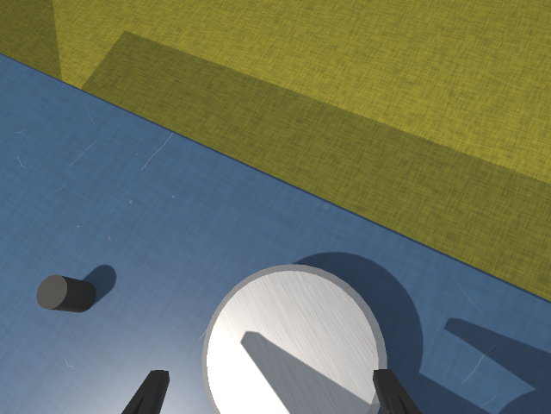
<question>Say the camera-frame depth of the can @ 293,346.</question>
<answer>Close to 16.8cm.</answer>
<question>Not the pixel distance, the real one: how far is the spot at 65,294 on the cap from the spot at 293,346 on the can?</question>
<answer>Approximately 13.1cm.</answer>
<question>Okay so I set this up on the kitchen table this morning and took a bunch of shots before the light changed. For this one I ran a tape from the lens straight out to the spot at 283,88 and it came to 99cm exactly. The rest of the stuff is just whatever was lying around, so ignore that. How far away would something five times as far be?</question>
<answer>Going by the figure you gave, it's 495cm.</answer>
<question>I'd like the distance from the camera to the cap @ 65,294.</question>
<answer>Depth: 20.7cm.</answer>
